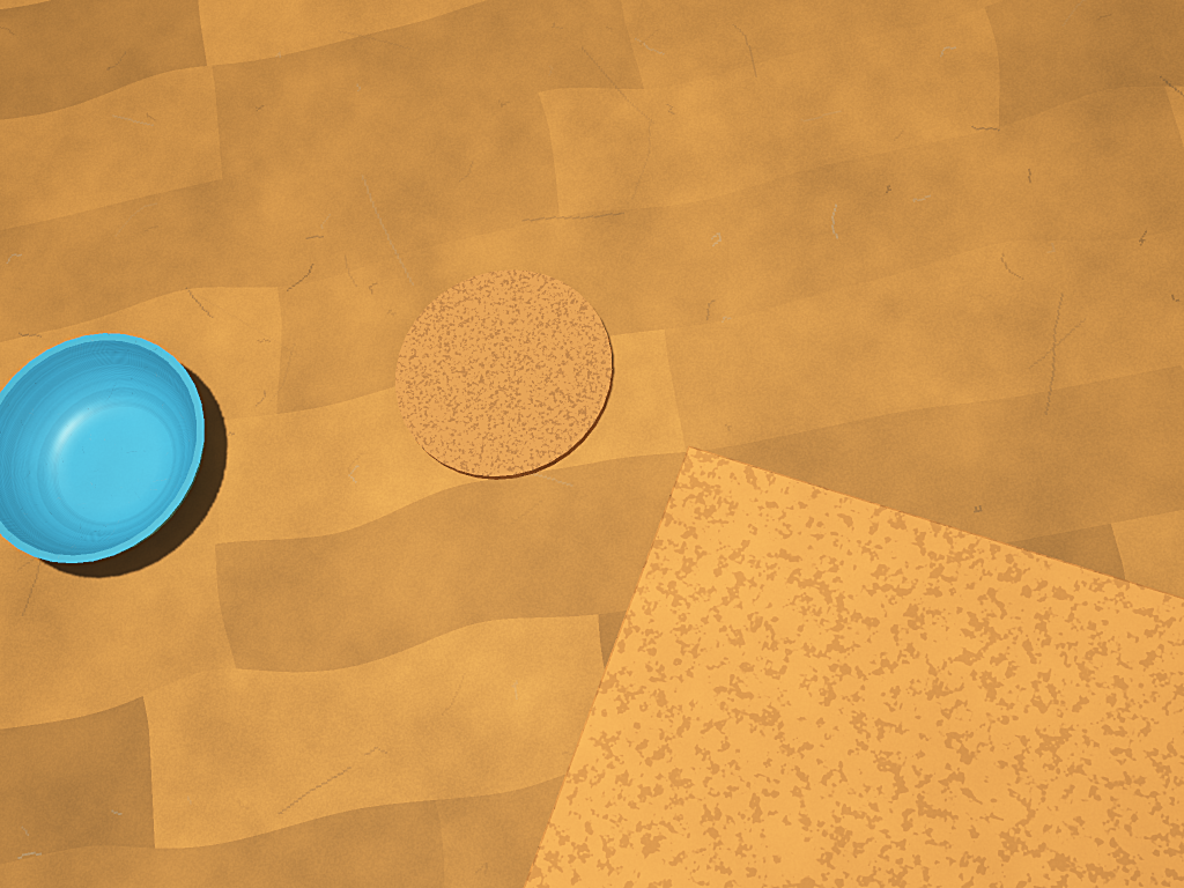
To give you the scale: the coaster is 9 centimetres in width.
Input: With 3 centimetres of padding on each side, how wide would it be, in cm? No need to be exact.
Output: 15 centimetres
